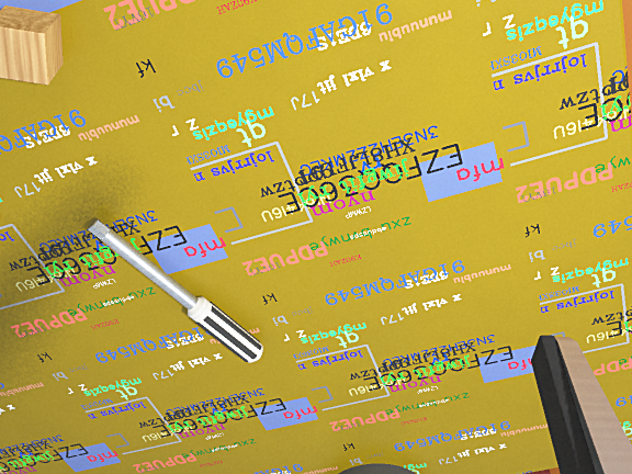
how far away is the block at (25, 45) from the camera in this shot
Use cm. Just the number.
32
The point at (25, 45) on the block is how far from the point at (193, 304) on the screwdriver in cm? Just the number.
19
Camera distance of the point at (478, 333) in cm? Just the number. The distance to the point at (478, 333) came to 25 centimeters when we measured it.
25
